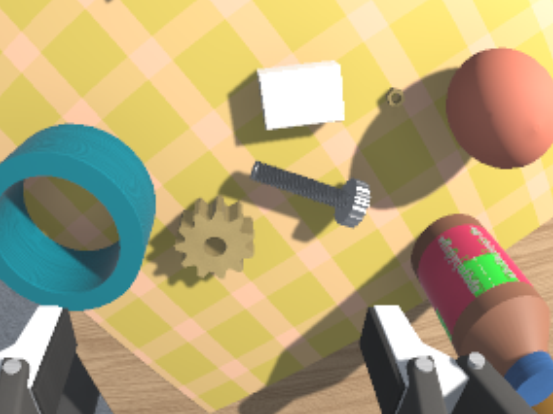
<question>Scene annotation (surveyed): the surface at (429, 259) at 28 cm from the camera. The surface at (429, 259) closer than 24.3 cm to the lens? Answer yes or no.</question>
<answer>No.</answer>
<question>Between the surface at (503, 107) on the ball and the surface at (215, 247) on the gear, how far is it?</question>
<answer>18.1 cm.</answer>
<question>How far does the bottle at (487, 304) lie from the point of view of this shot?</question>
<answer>22.1 cm.</answer>
